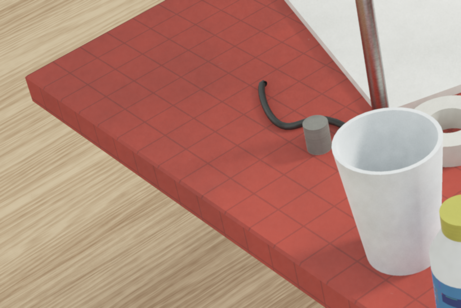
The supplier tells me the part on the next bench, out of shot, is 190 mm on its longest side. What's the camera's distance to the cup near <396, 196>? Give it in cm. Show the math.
True size: about 11.4 cm
Opposite edges: (387, 108), (387, 273)
Apparent size = 273 - 108 = 165 px
Focal length: about 1470 px
Distance from the camera = focal length * true size / apparent size = 1470 * 11.4 / 165 = 101.6 cm
